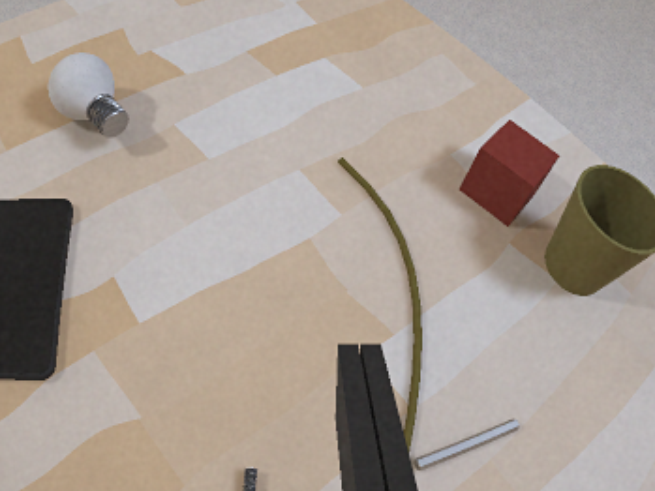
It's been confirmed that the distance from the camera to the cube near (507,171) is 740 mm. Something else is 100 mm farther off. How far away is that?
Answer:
840 mm
